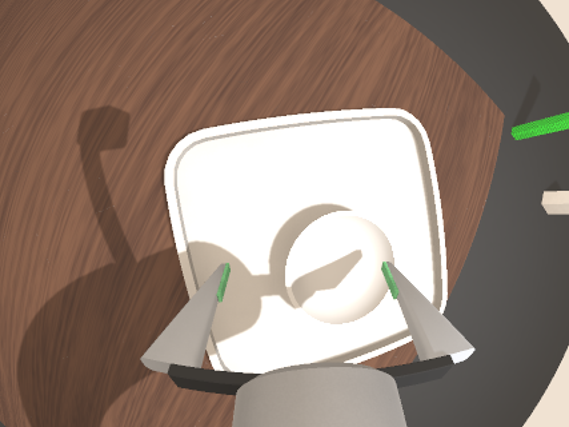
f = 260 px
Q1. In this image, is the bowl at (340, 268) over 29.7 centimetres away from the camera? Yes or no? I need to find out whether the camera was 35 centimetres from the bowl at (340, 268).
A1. No.

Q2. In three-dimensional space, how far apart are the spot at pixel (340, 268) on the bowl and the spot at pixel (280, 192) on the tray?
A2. I get 6.6 centimetres.

